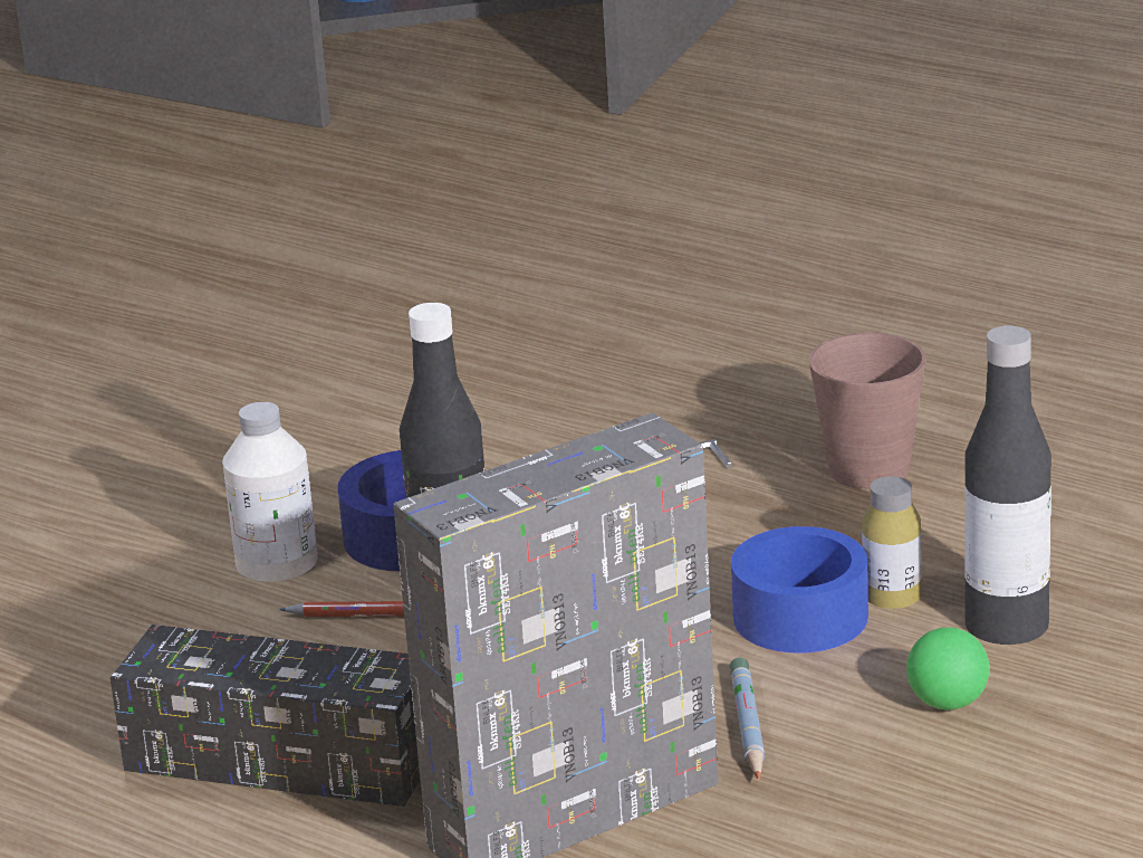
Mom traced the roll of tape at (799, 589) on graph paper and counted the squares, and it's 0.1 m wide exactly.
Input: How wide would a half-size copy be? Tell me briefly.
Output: It works out to 0.05 m.
